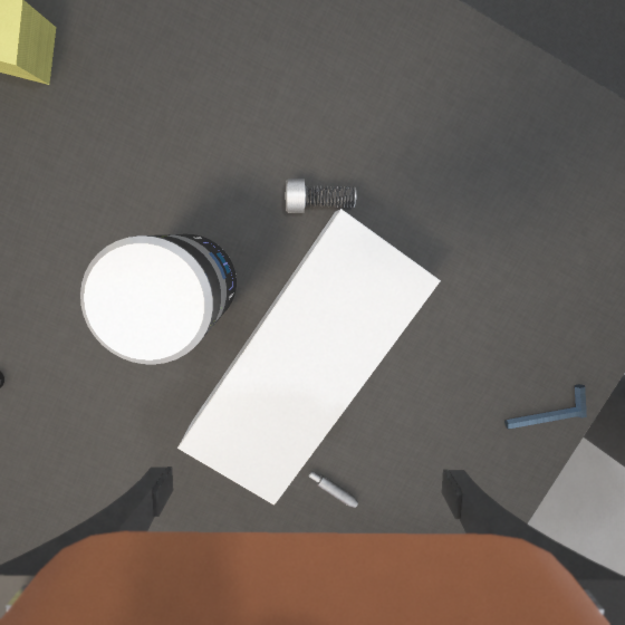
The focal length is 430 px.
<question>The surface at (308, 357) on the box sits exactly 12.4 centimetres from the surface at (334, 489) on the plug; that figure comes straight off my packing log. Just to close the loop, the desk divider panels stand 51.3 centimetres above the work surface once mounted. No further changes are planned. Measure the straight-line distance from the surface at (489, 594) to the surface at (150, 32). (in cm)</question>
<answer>It comes to 33.5 centimetres.</answer>
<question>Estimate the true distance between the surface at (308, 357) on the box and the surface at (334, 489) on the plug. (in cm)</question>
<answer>Straight line: 12.4 centimetres.</answer>
